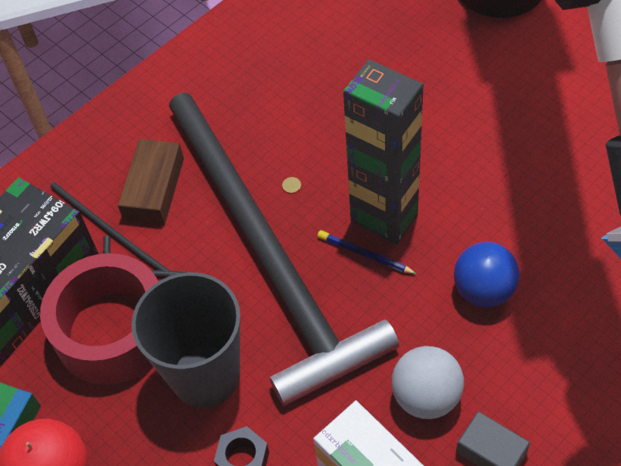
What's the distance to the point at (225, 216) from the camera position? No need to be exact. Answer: 39 in
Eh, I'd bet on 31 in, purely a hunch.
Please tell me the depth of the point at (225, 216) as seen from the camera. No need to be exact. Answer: 39 in
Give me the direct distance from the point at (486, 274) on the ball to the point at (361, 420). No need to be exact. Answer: 7 in
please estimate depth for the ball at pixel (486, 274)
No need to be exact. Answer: 35 in
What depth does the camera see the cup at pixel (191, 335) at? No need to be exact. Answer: 36 in
